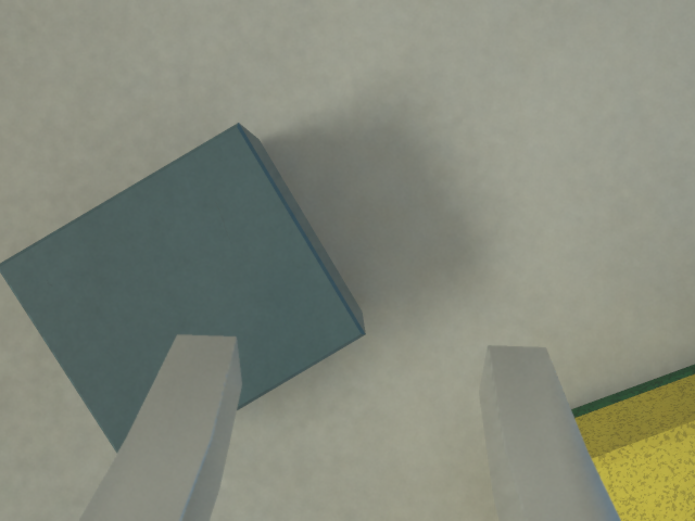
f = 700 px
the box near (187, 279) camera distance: 15.8 cm.
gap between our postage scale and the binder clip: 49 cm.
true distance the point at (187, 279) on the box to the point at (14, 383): 7.6 cm.
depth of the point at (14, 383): 19.9 cm.
